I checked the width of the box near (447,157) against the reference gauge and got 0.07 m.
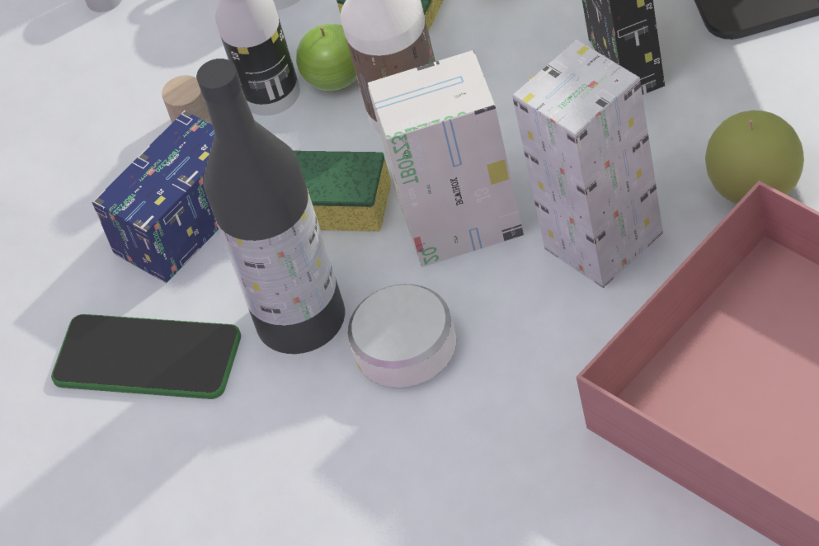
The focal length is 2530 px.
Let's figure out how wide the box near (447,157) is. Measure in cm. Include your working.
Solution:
True size = 7.0 cm (as stated)
No estimate is needed, so the answer is 7.0 cm.
